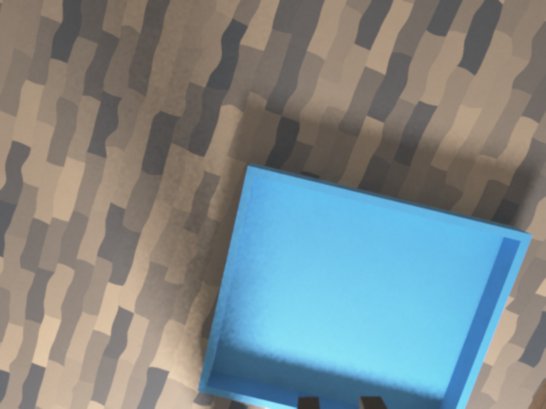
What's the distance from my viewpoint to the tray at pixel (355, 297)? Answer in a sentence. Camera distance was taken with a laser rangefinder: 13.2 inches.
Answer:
The camera is separated from the tray at pixel (355, 297) by 13.2 inches.
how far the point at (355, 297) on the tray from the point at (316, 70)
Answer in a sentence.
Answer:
Going straight from the point at (355, 297) on the tray to the point at (316, 70) covers 7.5 inches.
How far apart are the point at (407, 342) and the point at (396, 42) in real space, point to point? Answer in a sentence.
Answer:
From the point at (407, 342) to the point at (396, 42) it is 9.8 inches.
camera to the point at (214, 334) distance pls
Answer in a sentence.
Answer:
In camera coordinates, the point at (214, 334) has a depth of 12.8 inches.
